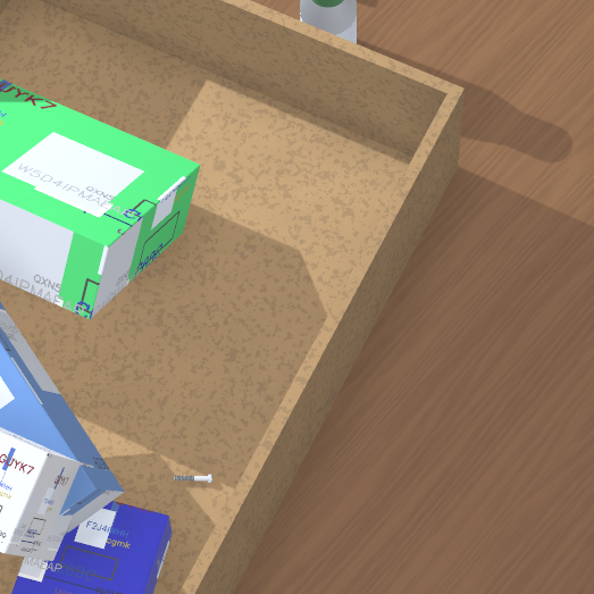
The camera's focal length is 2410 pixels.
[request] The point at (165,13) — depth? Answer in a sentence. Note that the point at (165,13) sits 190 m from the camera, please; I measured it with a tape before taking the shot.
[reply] 190 m can't be right. It looks like about 1.87 m.
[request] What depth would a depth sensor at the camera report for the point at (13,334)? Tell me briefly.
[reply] About 1.7 m from the camera.
